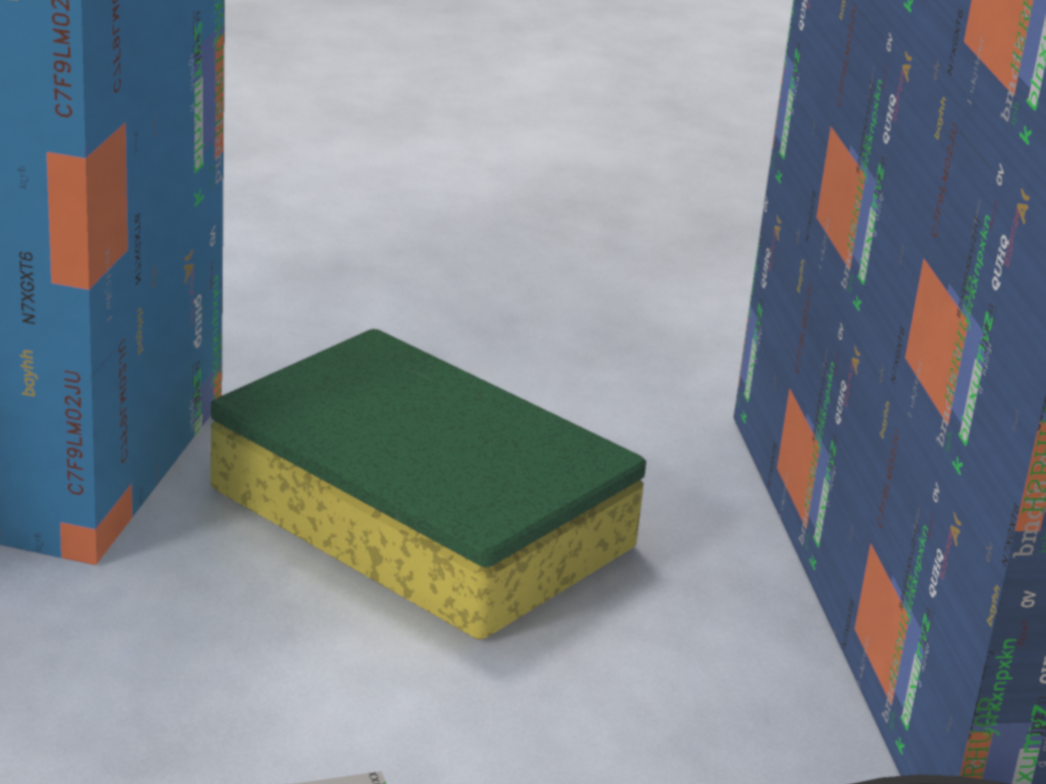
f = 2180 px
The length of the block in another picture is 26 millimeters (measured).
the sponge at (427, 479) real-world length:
112 millimeters.
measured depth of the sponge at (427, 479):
567 millimeters.
